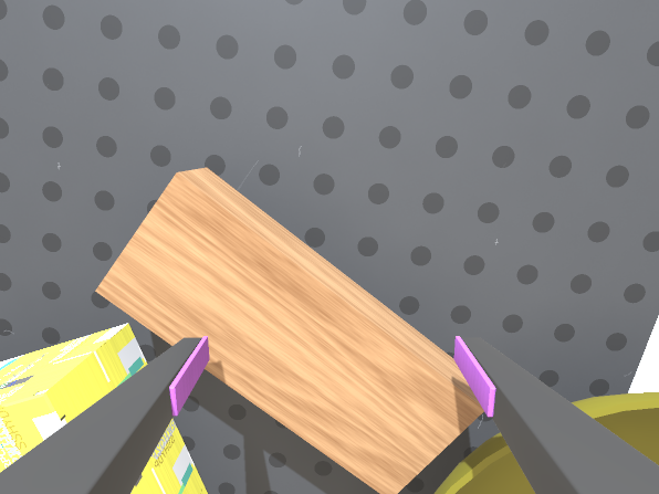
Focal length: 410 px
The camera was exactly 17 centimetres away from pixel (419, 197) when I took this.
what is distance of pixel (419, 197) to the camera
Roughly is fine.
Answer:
17 centimetres
